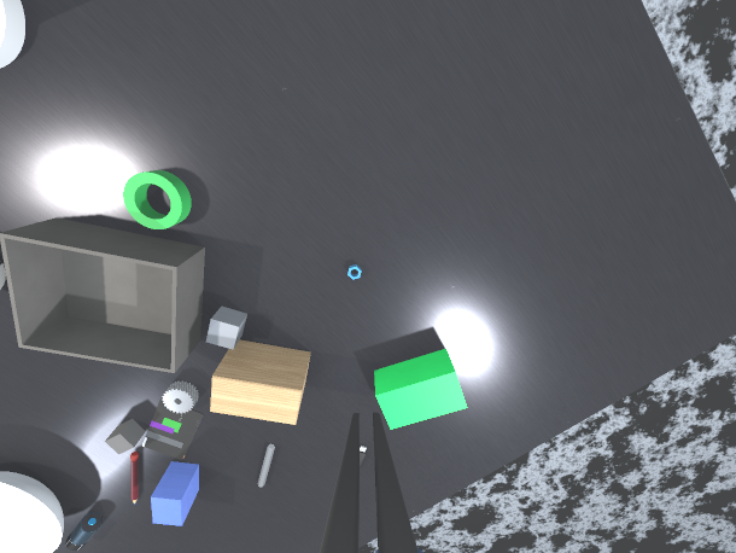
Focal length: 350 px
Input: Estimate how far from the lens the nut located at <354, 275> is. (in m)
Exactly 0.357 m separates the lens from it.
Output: 0.357
